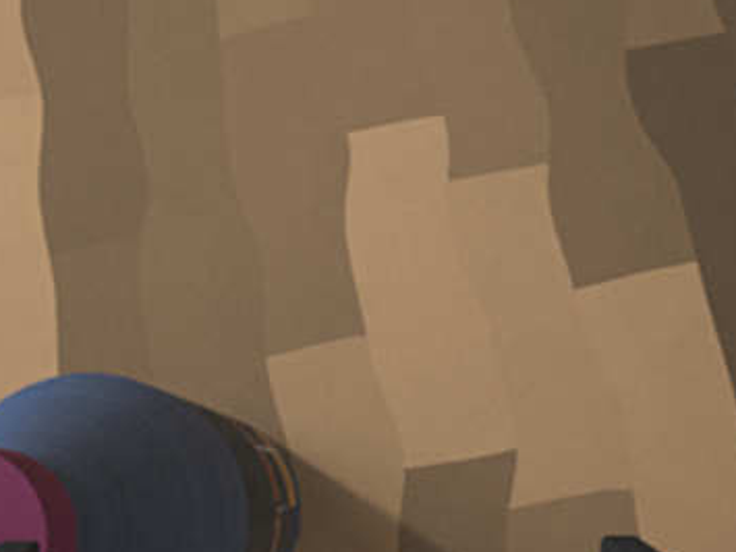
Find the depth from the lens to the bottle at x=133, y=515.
16.4 cm
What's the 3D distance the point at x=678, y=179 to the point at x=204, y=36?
19 cm
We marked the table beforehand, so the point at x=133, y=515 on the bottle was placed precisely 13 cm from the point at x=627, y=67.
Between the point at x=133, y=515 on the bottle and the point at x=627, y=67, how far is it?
13 cm
